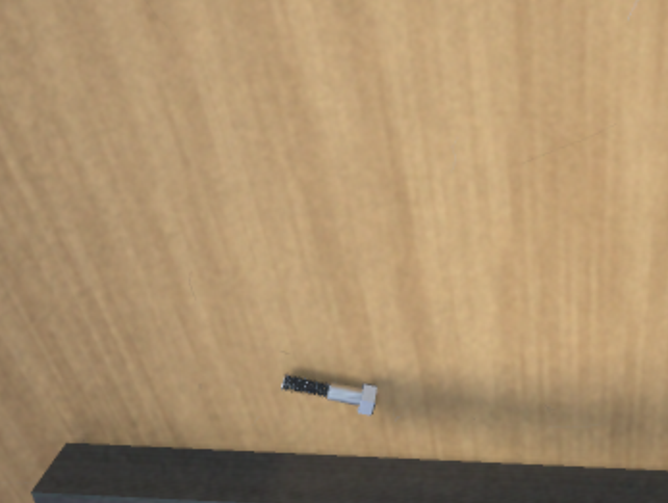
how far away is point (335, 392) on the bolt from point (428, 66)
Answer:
8.1 cm.
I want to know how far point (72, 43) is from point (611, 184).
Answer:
11.7 cm.
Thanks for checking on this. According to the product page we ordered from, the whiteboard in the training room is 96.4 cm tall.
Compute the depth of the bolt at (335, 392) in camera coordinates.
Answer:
15.3 cm.
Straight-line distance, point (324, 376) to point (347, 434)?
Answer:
2.1 cm.
